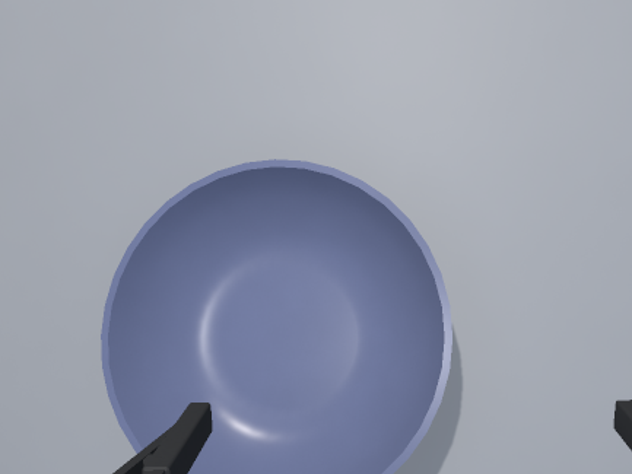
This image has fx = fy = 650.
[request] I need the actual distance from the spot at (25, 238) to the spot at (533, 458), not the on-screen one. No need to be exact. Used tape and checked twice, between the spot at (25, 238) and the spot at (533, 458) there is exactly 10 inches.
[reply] 10 inches.
